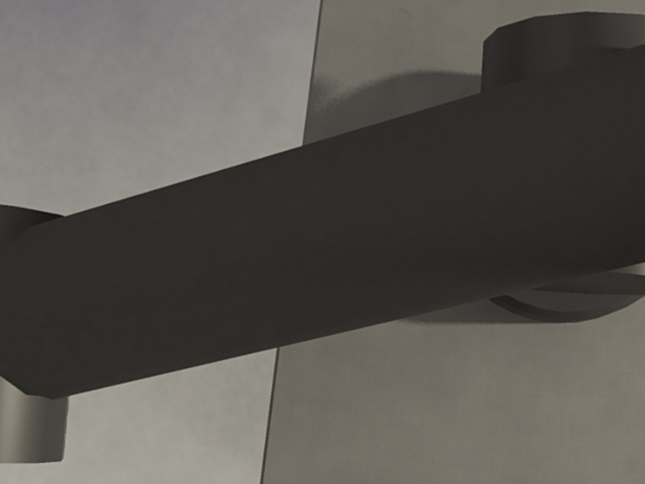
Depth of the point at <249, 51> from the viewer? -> That's 155.1 cm.
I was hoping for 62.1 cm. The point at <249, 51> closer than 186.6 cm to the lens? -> yes
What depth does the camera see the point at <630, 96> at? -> It's roughly 41.1 cm from the lens.
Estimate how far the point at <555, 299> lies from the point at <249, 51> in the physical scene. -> Straight line: 99.9 cm.
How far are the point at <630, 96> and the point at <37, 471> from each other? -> Around 123.3 cm, point to point.
